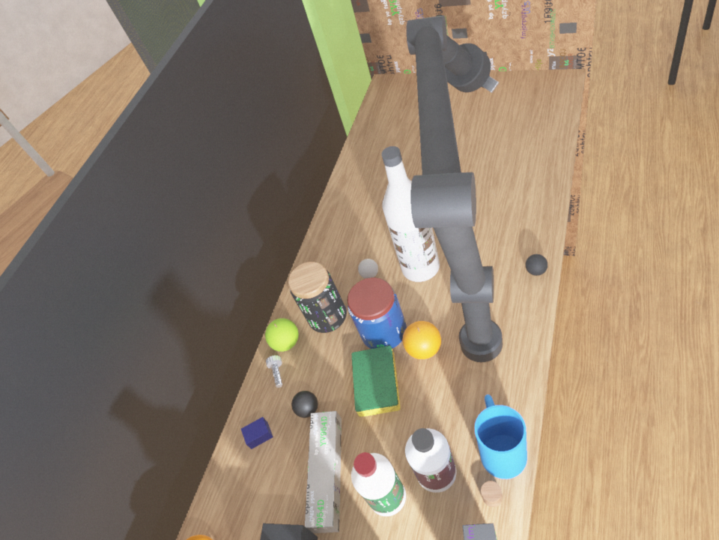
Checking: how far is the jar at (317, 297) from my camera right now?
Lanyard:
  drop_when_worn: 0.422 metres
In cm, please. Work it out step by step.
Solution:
Actual size ≈ 7.3 cm
Opposite edges: (299, 306), (335, 288)
Size in pixels = √((335 - 299)² + (306 - 288)²) = 40 px
Focal length ≈ 580 px
Distance from the camera = focal length · actual size / size in pixels = 580 · 7.3 / 40 = 105.8 cm
